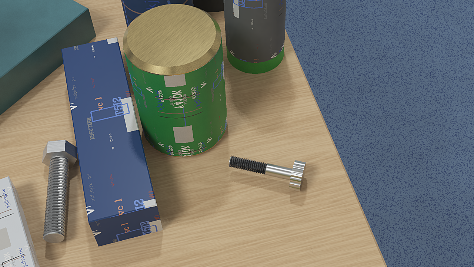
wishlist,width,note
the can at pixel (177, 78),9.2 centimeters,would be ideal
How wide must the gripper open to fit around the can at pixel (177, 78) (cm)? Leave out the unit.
7.2

